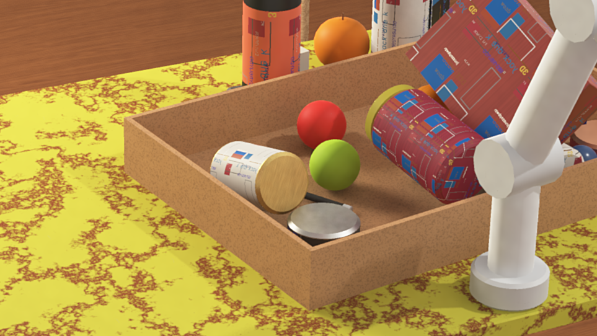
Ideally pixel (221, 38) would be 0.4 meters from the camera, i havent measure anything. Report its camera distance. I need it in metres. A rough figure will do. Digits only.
5.1
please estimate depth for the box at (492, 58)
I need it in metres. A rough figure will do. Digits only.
2.5
